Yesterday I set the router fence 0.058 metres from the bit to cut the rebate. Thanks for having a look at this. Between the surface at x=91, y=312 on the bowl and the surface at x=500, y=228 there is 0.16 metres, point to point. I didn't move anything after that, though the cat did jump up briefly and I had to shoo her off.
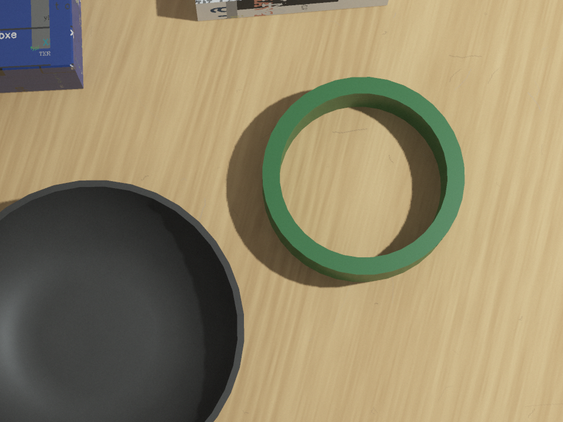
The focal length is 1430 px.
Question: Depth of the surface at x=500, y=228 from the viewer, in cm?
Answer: 55.2 cm

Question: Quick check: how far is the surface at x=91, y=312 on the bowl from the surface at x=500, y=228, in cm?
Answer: 16 cm

